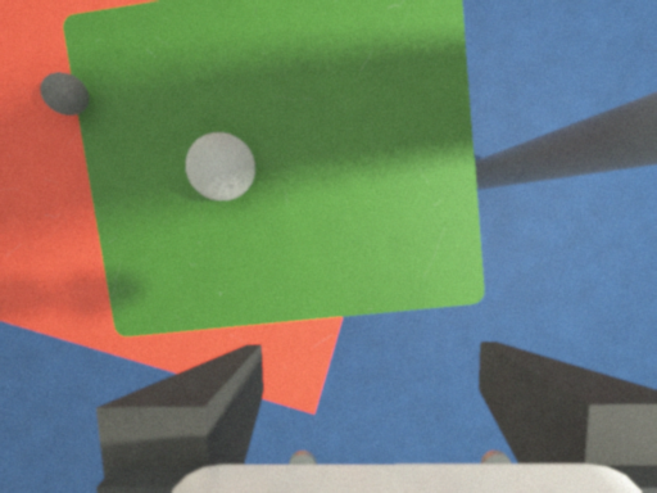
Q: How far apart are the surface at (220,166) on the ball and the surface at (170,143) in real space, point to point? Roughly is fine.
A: Roughly 10 centimeters.
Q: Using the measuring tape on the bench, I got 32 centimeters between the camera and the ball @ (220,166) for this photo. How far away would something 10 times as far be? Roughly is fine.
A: Going by the figure you gave, it's 320 centimeters.
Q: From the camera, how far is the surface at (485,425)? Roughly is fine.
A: Depth: 116 centimeters.
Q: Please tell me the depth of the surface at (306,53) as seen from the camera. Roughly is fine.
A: 36 centimeters.
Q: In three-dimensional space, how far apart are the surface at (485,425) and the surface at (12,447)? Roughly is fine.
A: I get 155 centimeters.
